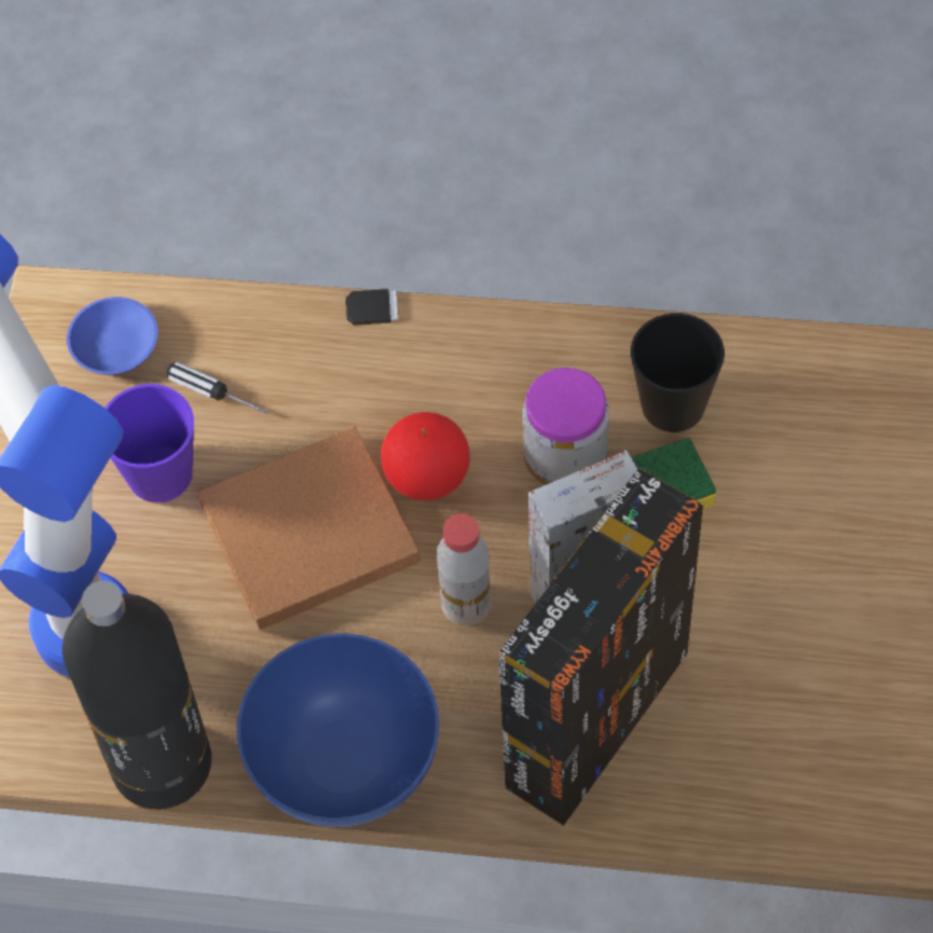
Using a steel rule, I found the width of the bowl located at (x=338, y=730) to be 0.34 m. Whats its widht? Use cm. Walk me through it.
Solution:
Physical size = 34.0 cm (as stated)
No estimate is needed, so the answer is 34.0 cm.
